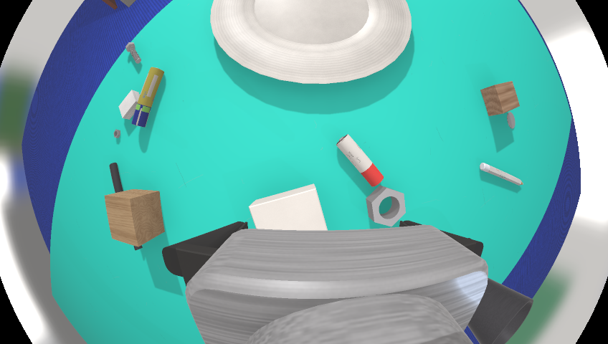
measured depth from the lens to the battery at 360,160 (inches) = 6.4
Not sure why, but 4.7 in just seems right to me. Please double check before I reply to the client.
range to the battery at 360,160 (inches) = 6.4
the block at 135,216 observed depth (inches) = 5.4
